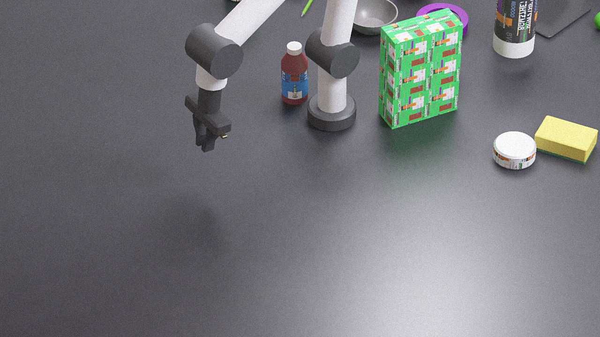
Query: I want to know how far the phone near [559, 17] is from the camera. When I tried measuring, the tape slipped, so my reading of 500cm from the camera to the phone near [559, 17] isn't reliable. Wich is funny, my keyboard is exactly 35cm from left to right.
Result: 391cm.
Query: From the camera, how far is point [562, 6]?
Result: 394cm.
